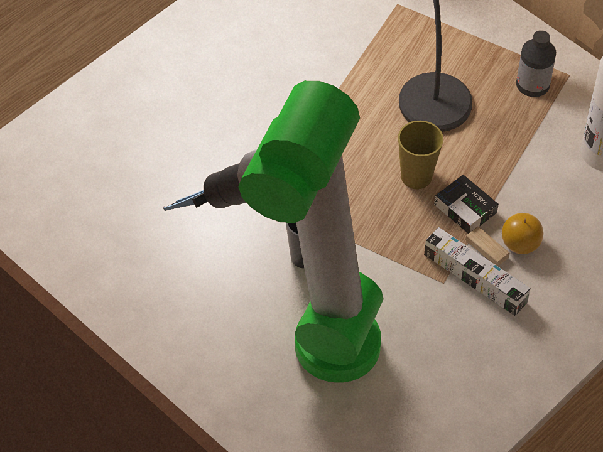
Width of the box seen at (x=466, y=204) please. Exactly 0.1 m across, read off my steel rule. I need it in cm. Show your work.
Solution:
True span ≈ 10.0 cm (as stated)
No estimate is needed, so the answer is 10.0 cm.
